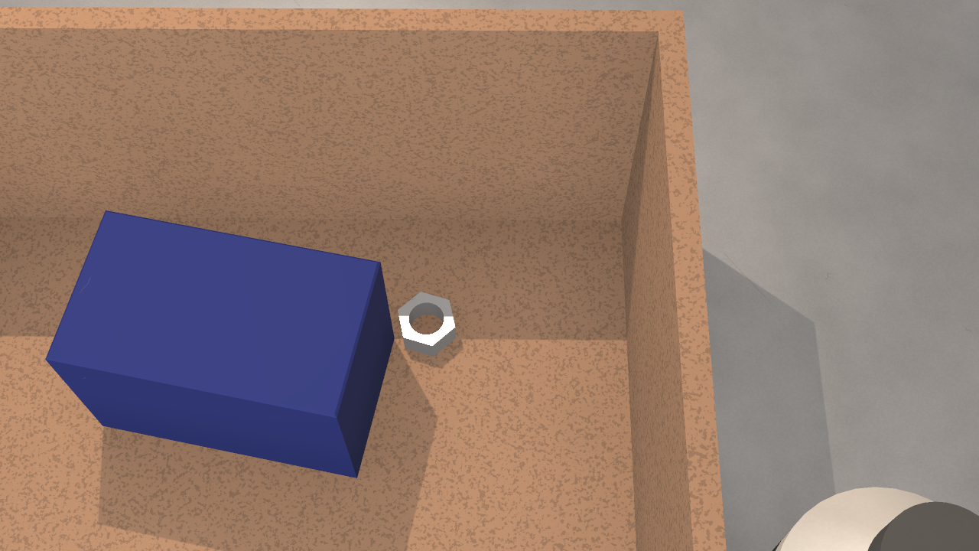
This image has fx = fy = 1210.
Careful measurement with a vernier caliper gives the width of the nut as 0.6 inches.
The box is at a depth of 12 inches.
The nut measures 0.6 inches across.
